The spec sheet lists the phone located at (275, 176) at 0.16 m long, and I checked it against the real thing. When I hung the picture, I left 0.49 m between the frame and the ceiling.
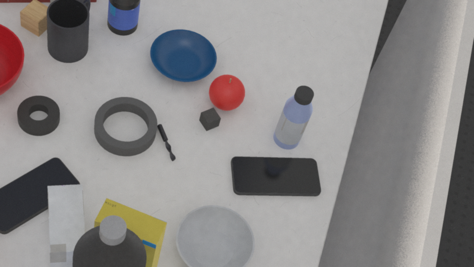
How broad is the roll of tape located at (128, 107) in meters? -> 0.11 m wide.
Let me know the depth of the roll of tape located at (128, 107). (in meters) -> Depth: 1.47 m.
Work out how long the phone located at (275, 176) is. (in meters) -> No need to estimate: it's 0.16 m.
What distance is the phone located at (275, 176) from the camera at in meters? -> The depth is 1.45 m.
